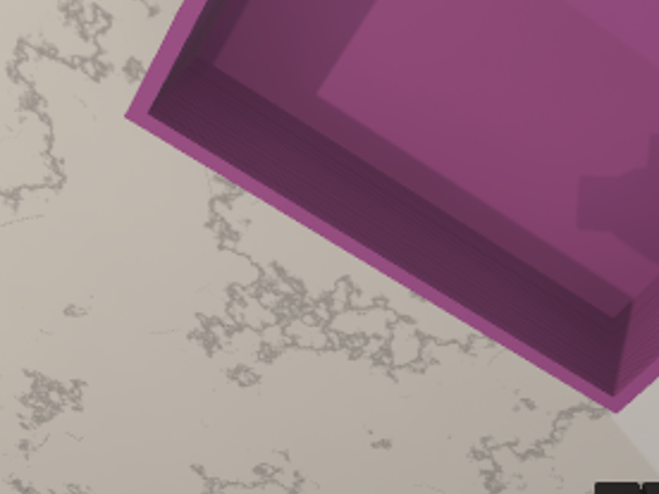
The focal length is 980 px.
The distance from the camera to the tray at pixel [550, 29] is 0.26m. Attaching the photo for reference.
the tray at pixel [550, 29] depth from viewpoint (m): 0.26
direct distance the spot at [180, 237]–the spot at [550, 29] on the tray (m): 0.143
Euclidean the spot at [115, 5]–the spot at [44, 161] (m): 0.064
